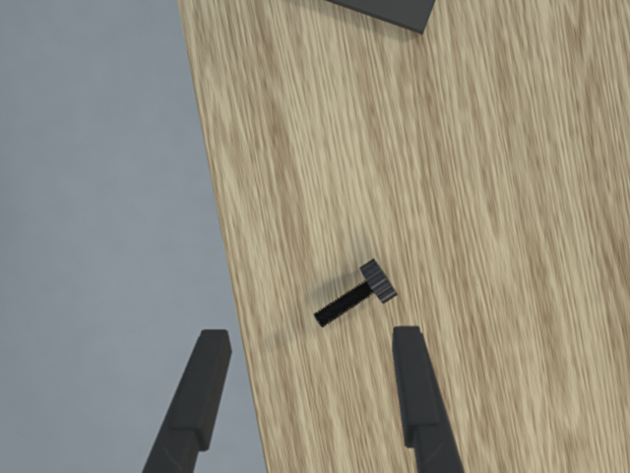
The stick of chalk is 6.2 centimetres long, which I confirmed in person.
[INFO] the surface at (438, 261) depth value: 26.1 centimetres
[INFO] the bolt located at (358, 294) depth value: 25.1 centimetres
